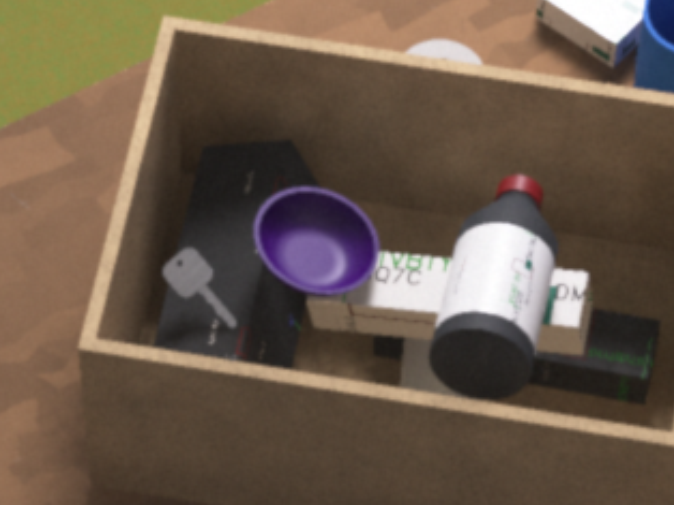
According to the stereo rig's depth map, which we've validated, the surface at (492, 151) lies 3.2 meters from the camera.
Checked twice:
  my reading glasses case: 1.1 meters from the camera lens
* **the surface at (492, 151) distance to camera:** 3.2 meters.
